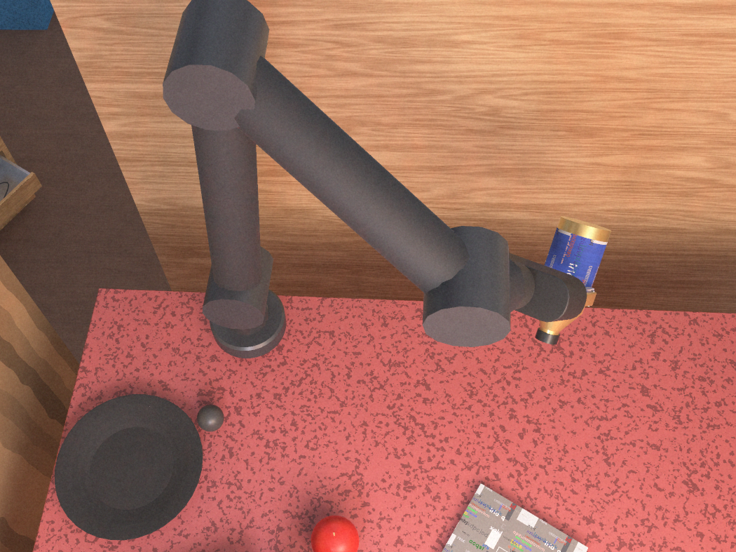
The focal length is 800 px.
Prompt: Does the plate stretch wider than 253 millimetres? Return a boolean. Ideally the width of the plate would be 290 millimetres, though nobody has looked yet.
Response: False

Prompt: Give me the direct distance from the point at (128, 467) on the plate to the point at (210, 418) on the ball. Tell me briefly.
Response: approx 140 millimetres

